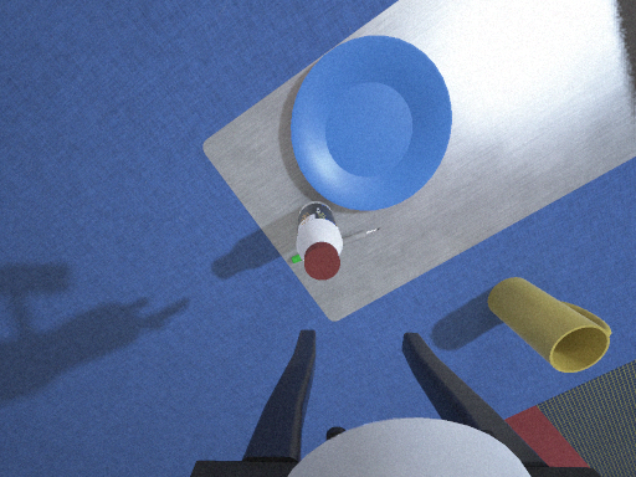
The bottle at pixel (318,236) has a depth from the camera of 24 cm.
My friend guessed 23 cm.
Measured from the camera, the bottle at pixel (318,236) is 24 cm away.
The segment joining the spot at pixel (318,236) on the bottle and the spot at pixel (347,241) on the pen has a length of 12.8 cm.
